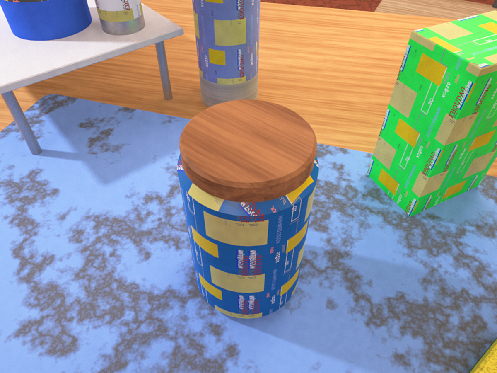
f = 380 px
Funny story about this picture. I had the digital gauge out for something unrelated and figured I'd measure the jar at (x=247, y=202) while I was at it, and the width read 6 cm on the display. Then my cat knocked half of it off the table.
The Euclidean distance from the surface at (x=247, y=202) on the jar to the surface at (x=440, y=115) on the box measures 15 cm.
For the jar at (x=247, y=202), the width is 6 cm.
